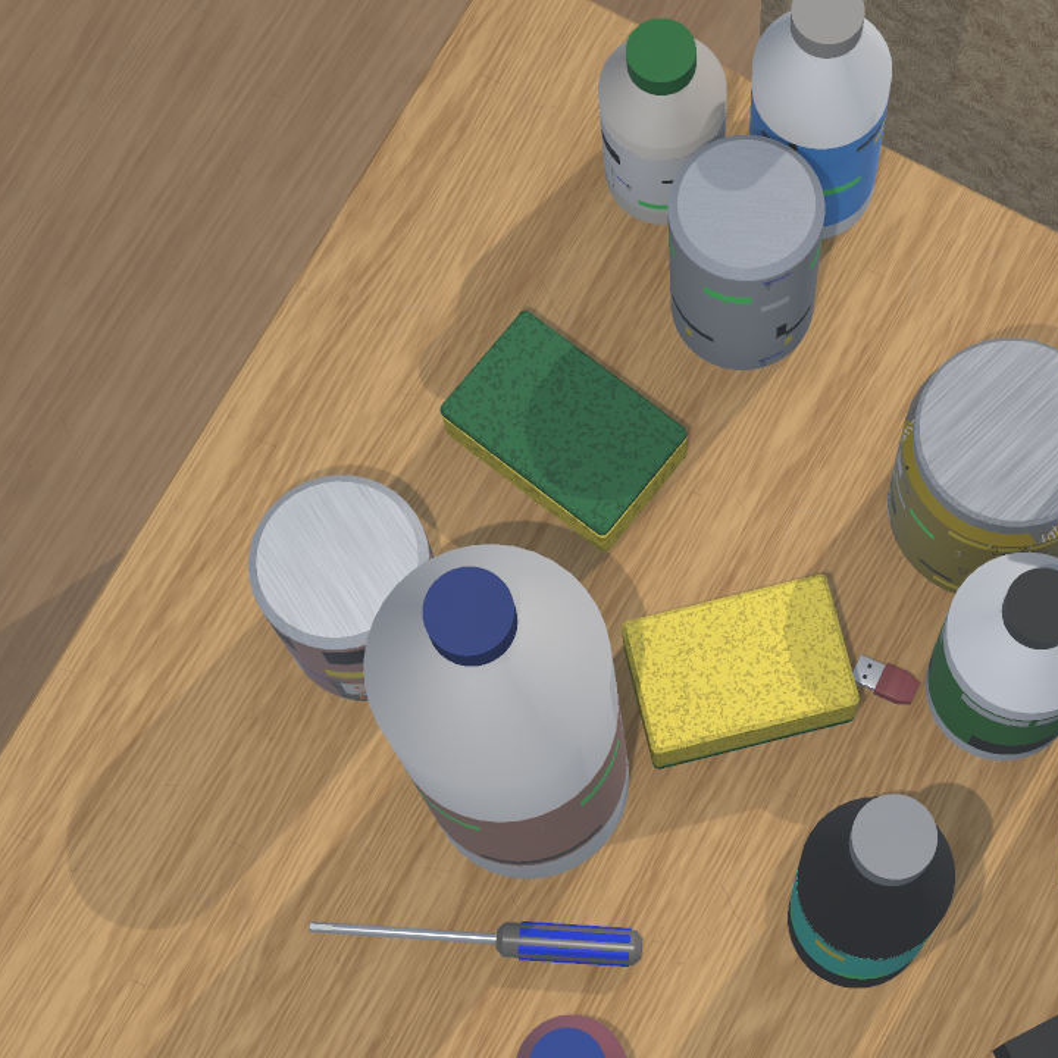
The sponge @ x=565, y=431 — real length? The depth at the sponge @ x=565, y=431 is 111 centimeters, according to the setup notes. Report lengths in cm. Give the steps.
Depth = 111.0 cm (given)
Edges: (477, 363), (651, 496)
Apparent size = √((651 - 477)² + (496 - 363)²) = 219 px
Focal length ≈ 2580 px
True size = depth · apparent size / focal length = 111.0 · 219 / 2580 = 9.4 cm
